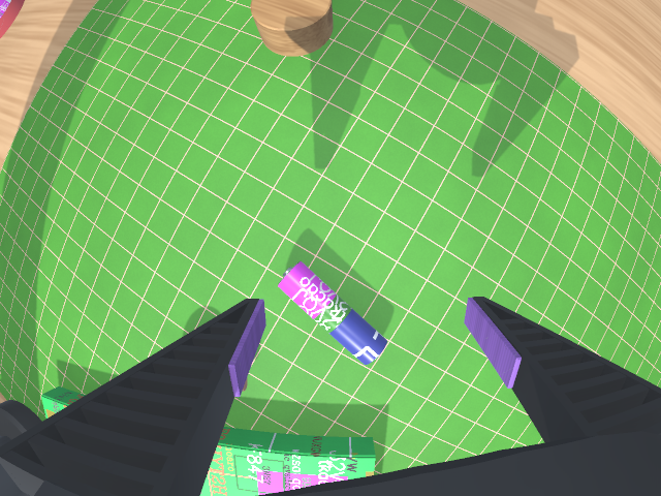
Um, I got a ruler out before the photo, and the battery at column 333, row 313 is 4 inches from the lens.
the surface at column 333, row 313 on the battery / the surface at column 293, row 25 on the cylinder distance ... 4 inches
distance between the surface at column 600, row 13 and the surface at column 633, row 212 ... 4 inches
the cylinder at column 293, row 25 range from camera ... 4 inches
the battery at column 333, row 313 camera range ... 4 inches
